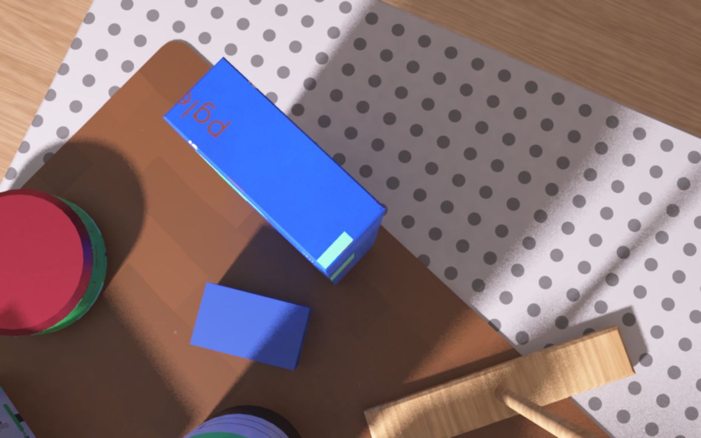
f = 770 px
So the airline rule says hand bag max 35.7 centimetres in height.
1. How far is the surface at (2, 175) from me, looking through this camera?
Around 134.8 centimetres
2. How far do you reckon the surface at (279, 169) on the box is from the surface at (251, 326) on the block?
Around 16 centimetres
